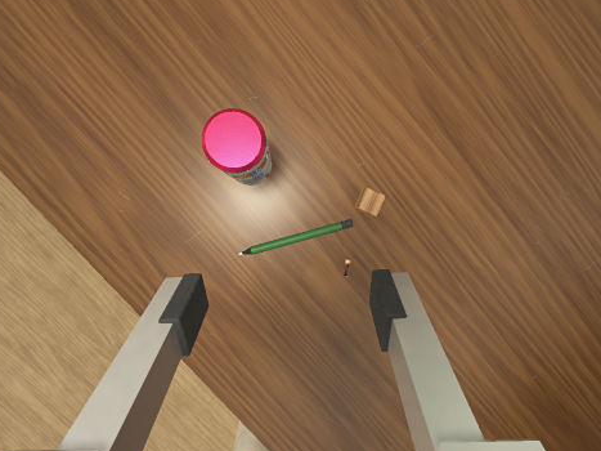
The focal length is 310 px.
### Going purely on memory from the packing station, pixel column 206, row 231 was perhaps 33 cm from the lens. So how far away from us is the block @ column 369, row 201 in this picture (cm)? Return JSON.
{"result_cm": 37.5}

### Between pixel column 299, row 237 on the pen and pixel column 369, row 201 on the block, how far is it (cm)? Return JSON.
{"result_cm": 9.7}

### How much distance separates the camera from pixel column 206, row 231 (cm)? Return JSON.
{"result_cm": 39.1}

